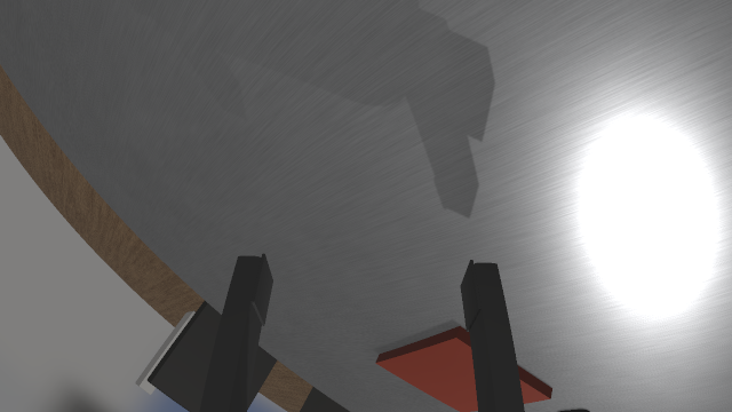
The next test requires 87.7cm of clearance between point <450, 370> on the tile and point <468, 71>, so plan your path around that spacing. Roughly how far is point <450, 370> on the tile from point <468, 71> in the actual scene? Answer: about 18.4cm
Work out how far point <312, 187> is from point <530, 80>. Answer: about 10.3cm
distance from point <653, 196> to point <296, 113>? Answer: about 13.4cm
